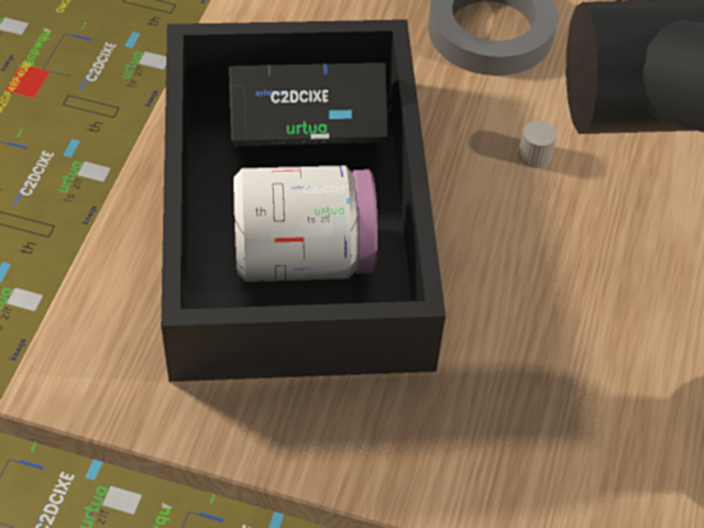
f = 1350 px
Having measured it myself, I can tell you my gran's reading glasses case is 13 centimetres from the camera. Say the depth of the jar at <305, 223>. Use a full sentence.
The distance from the camera to the jar at <305, 223> is 98.8 centimetres.

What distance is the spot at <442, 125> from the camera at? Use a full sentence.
Seen from the camera, the spot at <442, 125> lies at a depth of 115.8 centimetres.

